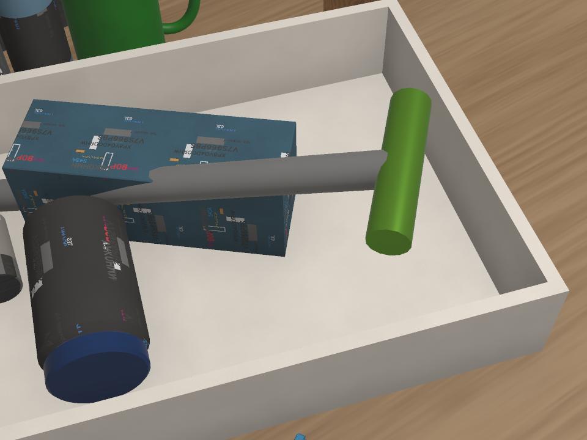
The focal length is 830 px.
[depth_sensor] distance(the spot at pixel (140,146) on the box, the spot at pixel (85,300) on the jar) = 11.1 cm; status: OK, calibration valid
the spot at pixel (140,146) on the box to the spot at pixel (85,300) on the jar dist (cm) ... 11.1
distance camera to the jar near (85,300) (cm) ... 44.9
